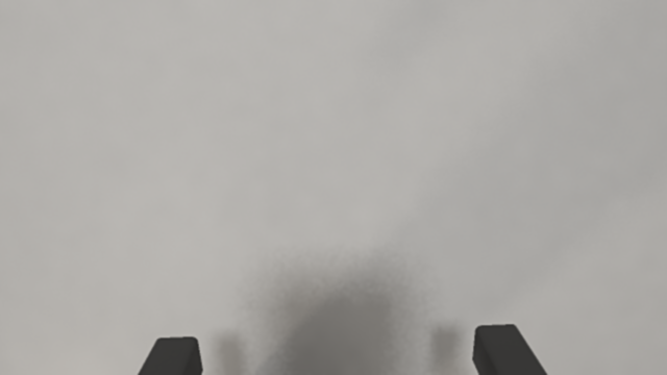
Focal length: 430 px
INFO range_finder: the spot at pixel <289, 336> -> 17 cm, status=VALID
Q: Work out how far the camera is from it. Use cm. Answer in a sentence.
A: No need to estimate: it's 17 centimeters.
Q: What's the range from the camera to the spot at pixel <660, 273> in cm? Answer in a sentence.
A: It's 16 centimeters away.
